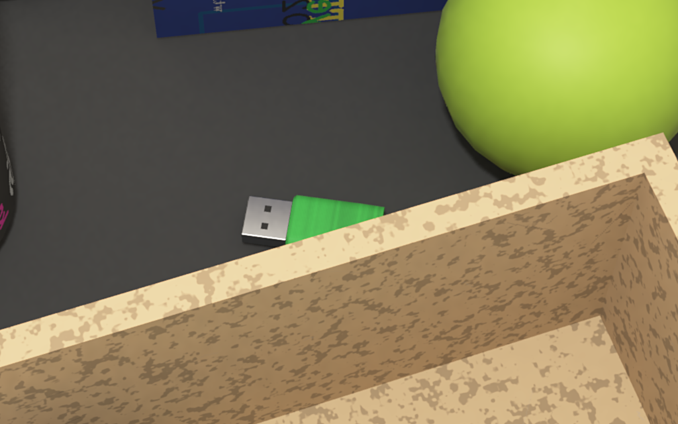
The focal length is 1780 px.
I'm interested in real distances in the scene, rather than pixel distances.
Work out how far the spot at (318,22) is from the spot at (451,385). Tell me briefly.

Looks like 11.9 centimetres.

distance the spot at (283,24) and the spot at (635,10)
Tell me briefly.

Just about 11.3 centimetres.

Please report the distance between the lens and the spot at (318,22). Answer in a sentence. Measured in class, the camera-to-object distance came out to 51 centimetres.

The depth is 51 centimetres.

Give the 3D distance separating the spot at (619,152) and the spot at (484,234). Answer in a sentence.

I get 3.6 centimetres.

